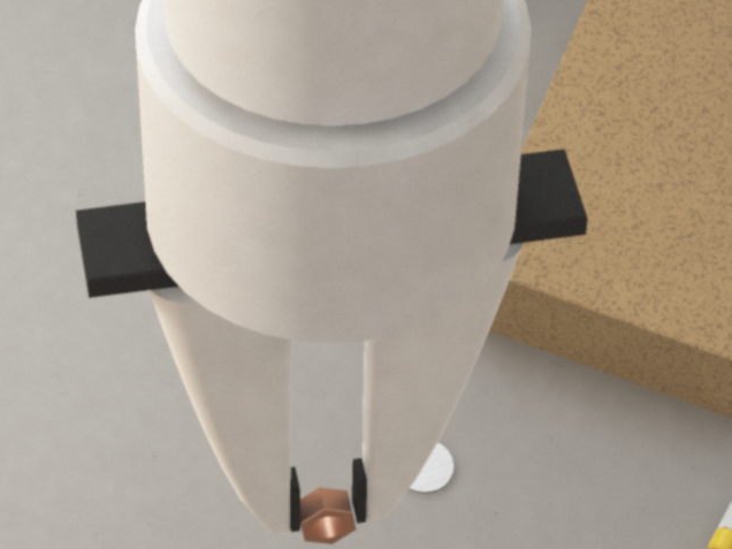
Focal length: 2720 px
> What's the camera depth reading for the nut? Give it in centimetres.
65.2
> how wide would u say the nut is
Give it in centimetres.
1.2
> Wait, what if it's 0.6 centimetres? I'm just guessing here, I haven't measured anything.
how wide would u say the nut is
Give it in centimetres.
1.2
